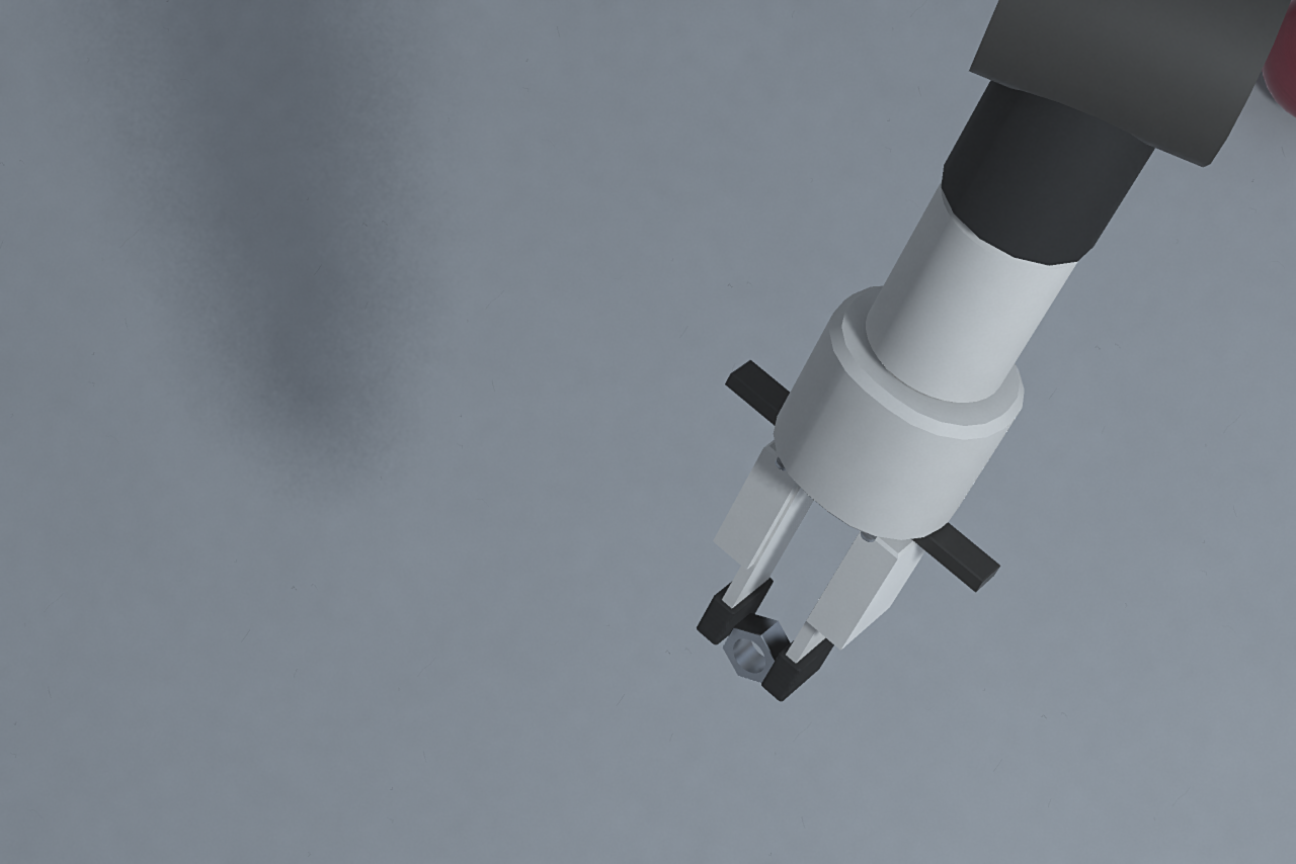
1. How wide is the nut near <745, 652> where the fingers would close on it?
Approx. 1.7 centimetres
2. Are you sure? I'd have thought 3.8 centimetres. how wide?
Approx. 1.7 centimetres
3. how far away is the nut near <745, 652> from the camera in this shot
Approx. 83.6 centimetres
